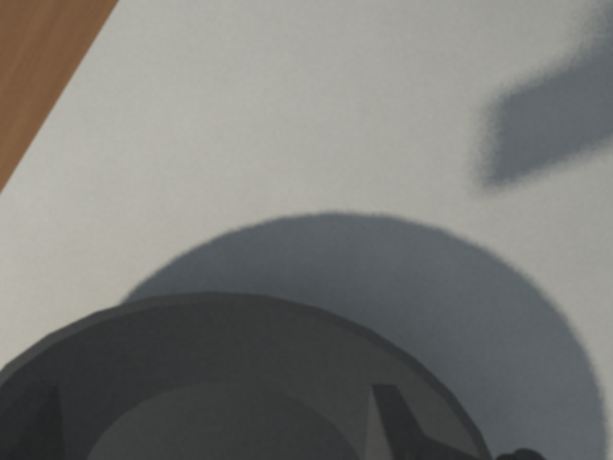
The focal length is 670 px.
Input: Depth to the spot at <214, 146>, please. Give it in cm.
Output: Close to 18.6 centimetres.
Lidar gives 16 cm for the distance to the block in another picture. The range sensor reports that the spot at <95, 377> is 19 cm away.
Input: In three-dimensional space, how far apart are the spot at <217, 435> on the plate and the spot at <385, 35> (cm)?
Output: I get 12.9 centimetres.
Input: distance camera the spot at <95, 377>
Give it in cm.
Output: I'll go with the given 19 centimetres.
